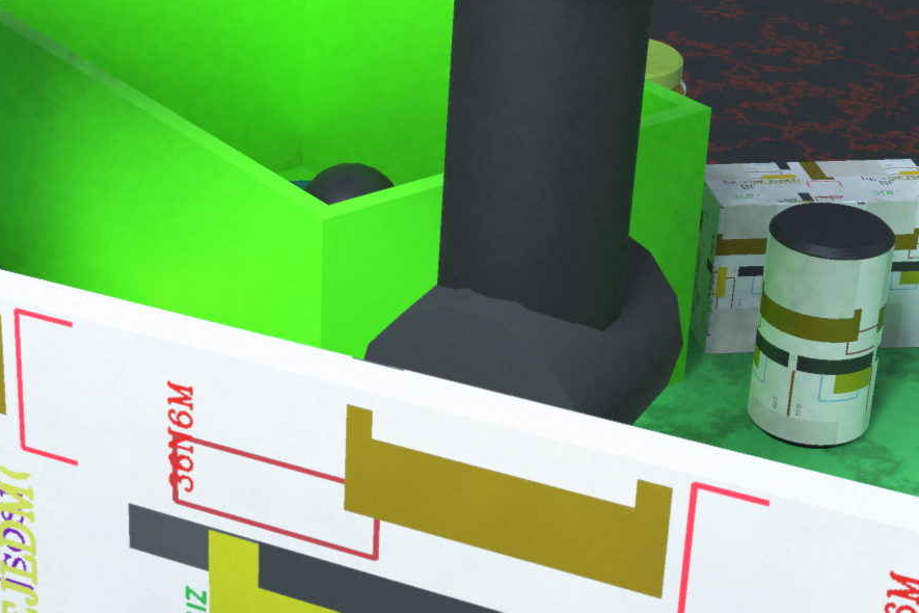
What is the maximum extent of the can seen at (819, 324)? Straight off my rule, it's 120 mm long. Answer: 120 mm
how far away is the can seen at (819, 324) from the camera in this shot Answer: 1040 mm
